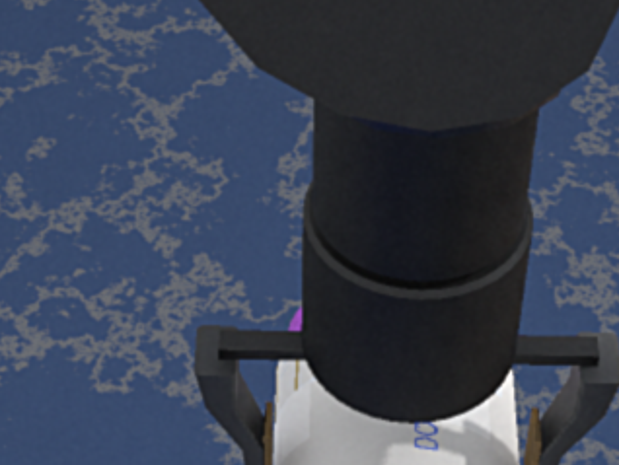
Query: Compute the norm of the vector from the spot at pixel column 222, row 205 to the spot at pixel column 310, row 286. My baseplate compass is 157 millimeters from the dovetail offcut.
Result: 1465 millimeters.
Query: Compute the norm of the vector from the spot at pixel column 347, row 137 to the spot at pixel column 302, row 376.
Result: 179 millimeters.
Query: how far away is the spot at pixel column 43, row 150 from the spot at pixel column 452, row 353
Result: 1570 millimeters.
